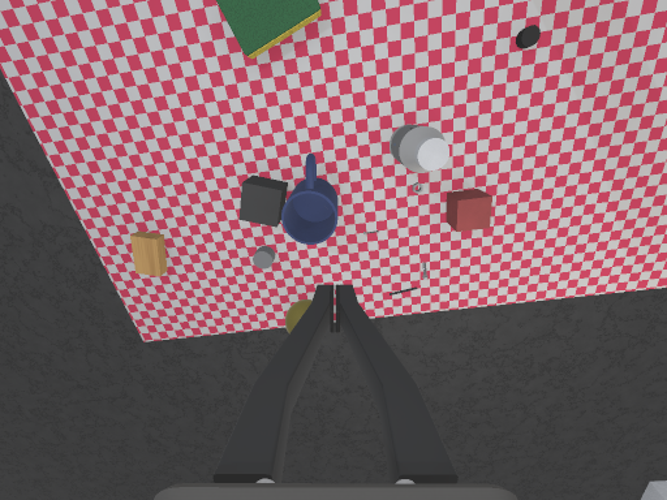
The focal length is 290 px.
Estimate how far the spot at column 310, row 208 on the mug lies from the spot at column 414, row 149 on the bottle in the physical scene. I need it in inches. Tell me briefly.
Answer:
Looks like 7 inches.
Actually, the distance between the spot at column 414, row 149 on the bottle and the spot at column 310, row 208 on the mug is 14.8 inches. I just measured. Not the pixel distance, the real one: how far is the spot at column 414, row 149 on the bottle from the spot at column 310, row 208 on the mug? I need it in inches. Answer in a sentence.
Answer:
No need to estimate: it's 14.8 inches.
